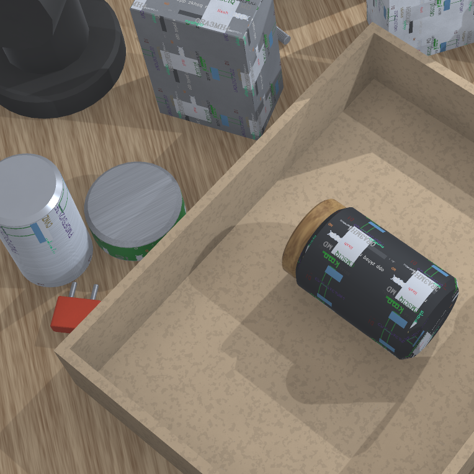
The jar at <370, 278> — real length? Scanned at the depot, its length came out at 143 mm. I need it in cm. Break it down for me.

Real span = 14.3 cm (as stated)
No estimate is needed, so the answer is 14.3 cm.
